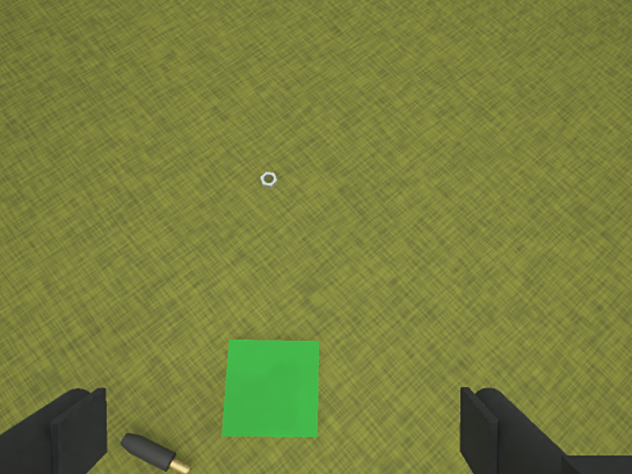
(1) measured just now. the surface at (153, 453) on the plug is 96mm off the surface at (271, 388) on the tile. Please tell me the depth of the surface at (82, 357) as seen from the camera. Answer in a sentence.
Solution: The camera is 389mm from the surface at (82, 357).
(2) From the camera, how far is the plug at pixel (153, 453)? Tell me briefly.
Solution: 353mm.
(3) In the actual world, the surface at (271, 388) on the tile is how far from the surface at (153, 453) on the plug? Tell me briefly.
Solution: 96mm, going by the figure you gave.
